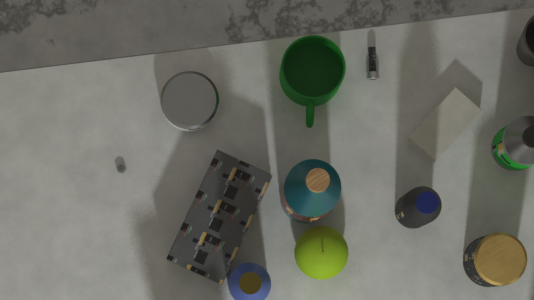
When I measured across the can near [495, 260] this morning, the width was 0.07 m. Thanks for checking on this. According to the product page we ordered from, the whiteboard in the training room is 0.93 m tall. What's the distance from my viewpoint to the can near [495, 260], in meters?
approximately 2.09 m

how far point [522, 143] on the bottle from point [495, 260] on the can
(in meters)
approximately 0.16 m

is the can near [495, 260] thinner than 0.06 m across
no

